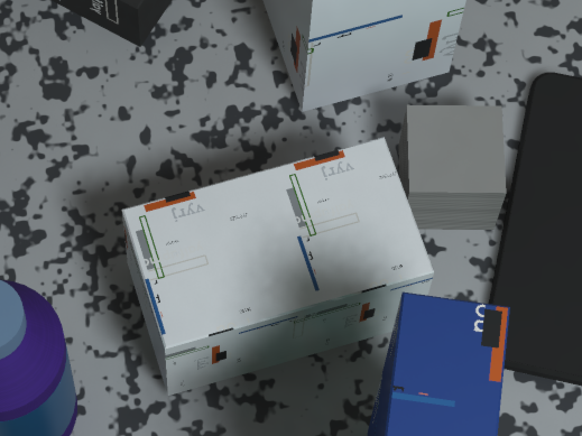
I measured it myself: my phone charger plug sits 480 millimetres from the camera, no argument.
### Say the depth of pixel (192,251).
834 millimetres.

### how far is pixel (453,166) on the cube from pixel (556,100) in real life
80 millimetres.

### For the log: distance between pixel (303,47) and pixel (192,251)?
113 millimetres.

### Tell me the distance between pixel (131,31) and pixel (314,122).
96 millimetres.

